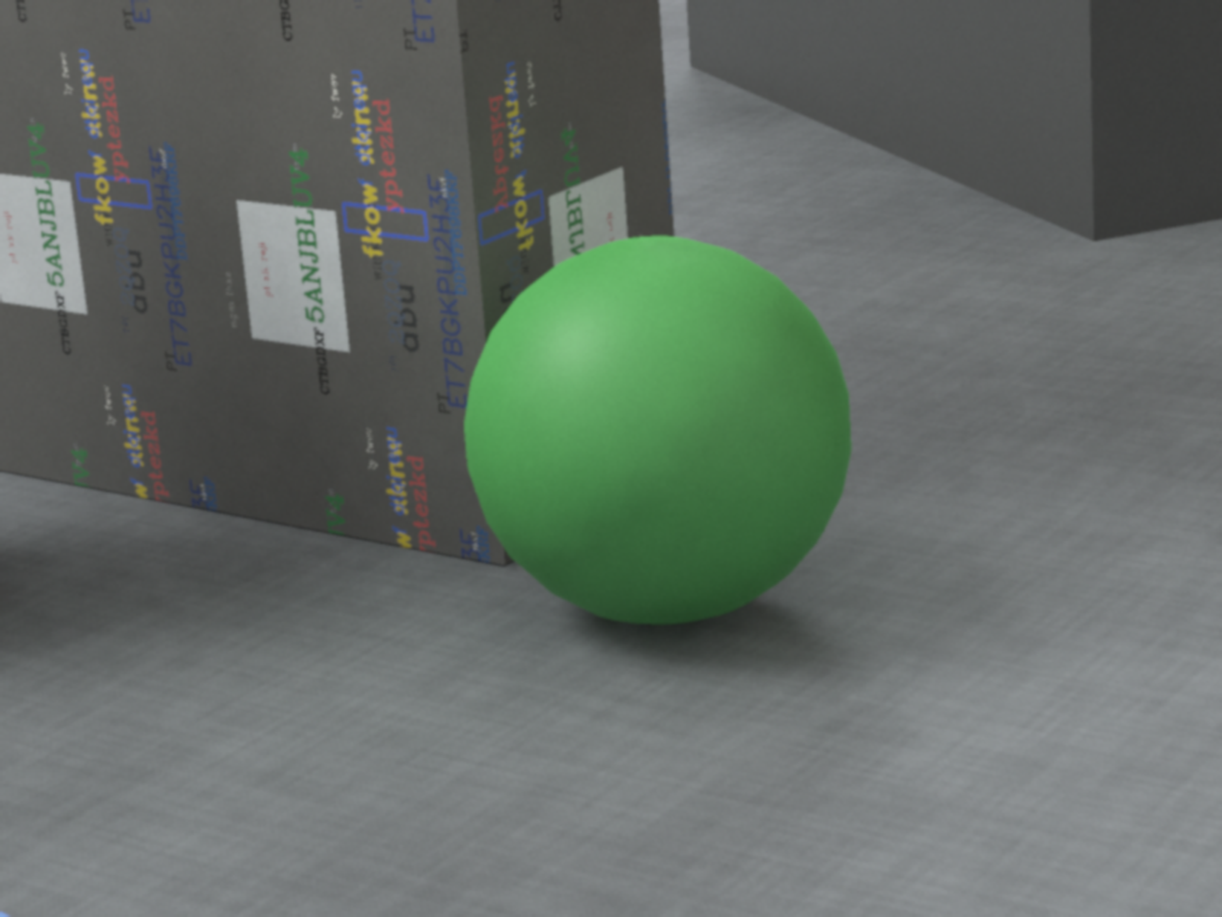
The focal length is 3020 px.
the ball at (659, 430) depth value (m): 0.487
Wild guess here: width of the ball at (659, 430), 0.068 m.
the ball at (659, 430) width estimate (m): 0.065
